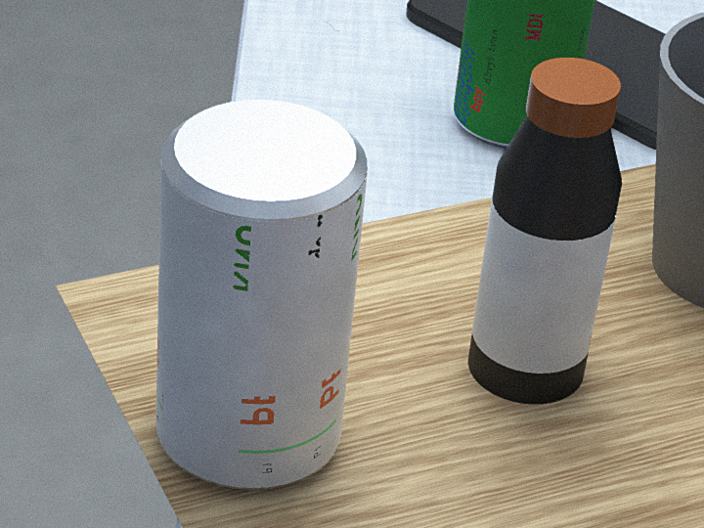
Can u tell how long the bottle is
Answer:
130 millimetres
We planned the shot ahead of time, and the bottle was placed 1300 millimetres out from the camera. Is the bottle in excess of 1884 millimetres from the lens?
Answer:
nope
